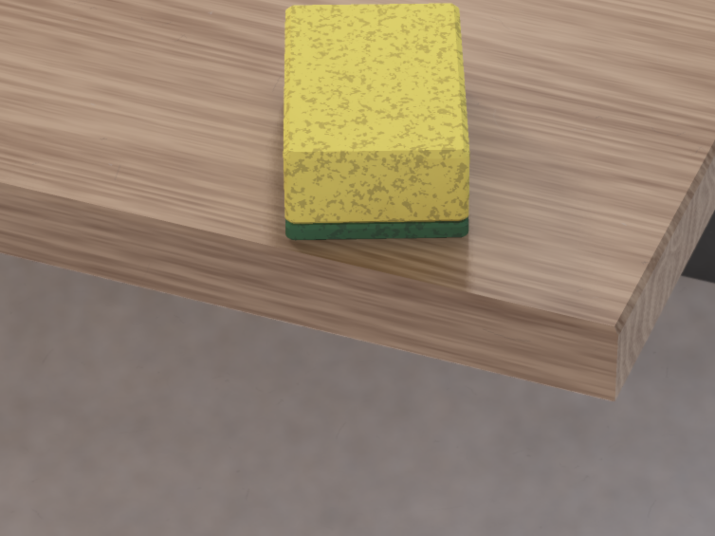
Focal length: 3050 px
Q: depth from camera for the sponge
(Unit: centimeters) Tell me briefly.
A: Somewhere near 98.1 cm.
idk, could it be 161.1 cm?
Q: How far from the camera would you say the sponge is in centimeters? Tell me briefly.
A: Estimated at 98.1 cm.
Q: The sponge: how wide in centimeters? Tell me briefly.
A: About 5.9 cm.
